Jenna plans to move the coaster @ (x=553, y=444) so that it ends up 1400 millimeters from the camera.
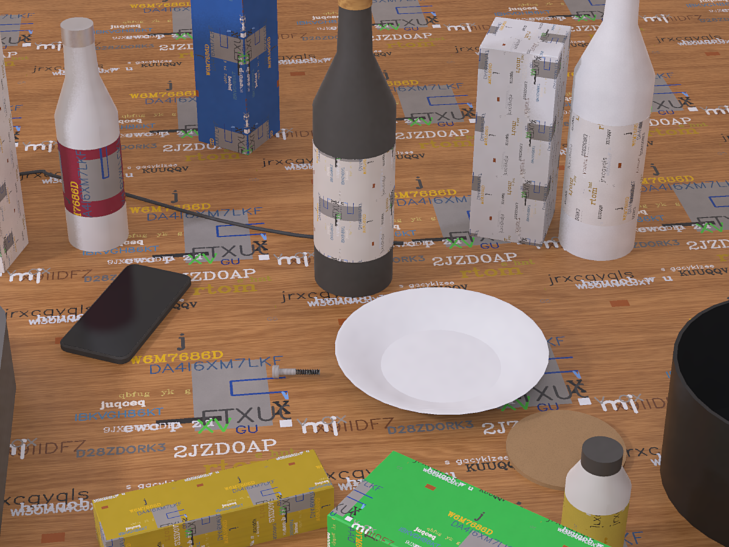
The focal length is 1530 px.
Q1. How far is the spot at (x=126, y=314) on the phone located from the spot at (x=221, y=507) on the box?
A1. approximately 317 millimeters

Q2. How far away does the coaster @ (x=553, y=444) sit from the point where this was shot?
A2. approximately 1269 millimeters

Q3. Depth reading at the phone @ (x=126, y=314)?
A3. approximately 1412 millimeters

